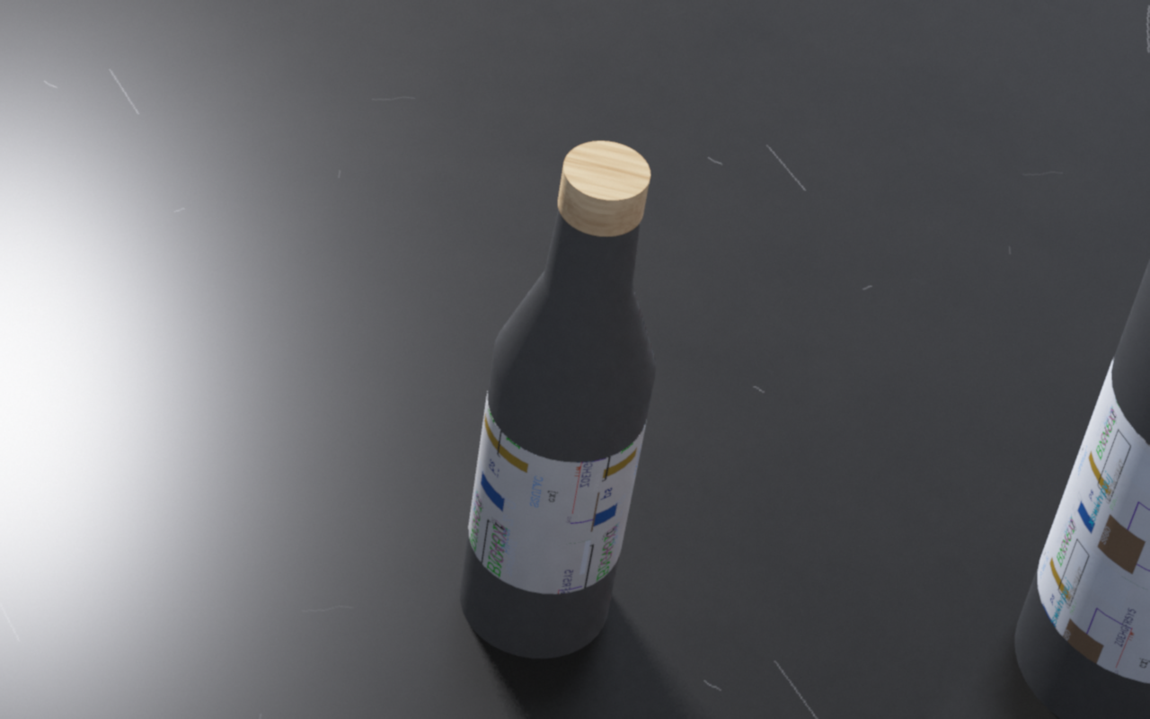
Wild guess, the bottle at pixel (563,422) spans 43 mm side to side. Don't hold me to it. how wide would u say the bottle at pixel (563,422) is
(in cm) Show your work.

Distance ≈ 102.8 cm
Edge pixels: (488, 387), (648, 411)
Size in the image = √((648 − 488)² + (411 − 387)²) = 162 px
Focal length ≈ 2820 px
Physical size = distance × size in the image ÷ focal length = 102.8 × 162 ÷ 2820 = 5.9 cm
